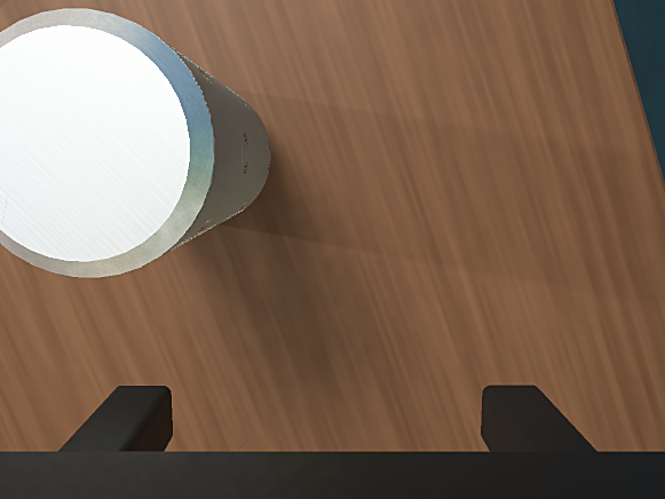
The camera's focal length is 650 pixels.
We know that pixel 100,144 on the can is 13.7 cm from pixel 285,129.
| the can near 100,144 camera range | 12.5 cm. |
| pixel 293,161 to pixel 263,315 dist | 6.4 cm. |
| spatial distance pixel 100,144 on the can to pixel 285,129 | 13.7 cm. |
